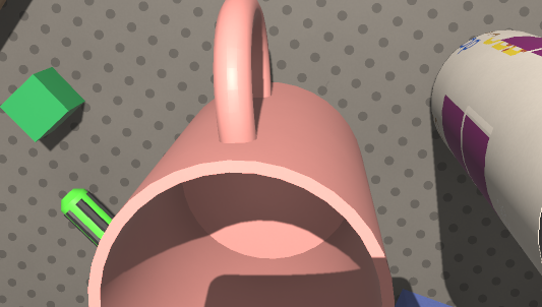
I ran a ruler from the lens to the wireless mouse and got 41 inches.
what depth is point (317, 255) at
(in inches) The distance from the camera to point (317, 255) is 10.2 inches.
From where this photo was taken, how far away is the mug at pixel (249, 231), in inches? The distance between the lens and the mug at pixel (249, 231) is 10.6 inches.
